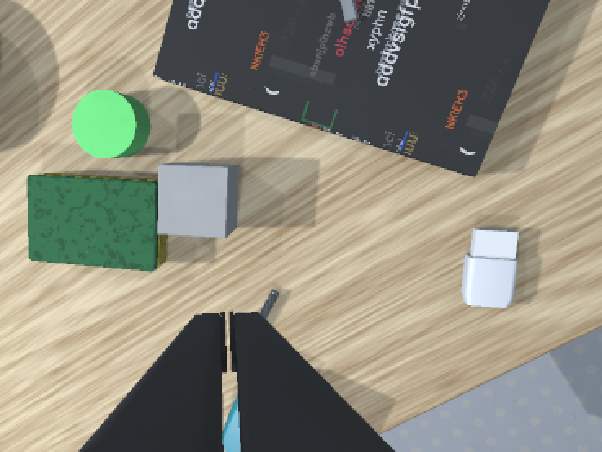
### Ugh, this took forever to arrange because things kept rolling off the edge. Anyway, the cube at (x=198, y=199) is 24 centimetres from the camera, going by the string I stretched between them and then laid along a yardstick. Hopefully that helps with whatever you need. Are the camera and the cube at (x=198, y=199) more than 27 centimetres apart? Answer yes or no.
no

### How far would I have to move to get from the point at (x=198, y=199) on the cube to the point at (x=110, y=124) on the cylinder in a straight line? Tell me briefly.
Straight line: 5.9 centimetres.

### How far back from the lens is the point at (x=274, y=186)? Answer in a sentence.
It's 27.2 centimetres away.

